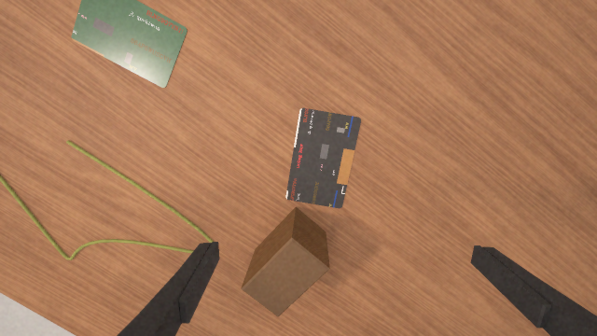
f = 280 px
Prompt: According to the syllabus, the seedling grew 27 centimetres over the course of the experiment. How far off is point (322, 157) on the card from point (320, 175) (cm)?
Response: Approx. 1.8 centimetres

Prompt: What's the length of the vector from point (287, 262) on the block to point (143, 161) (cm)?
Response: Approx. 16.5 centimetres

